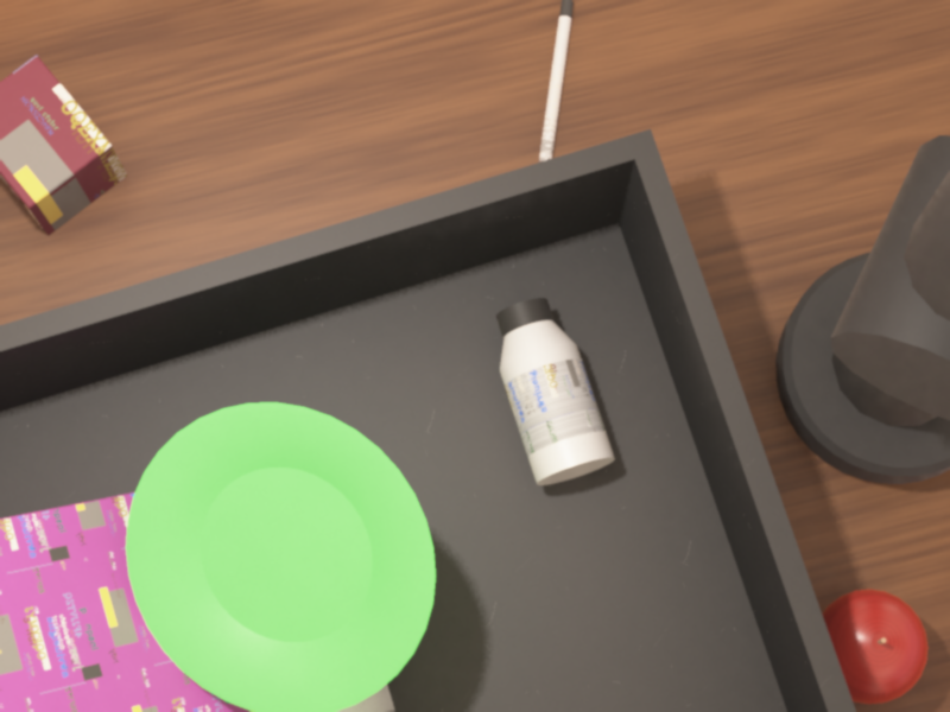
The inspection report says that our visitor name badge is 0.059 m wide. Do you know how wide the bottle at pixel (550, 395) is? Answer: Somewhere near 0.044 m.
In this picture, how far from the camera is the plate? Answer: Maybe 1.047 m.
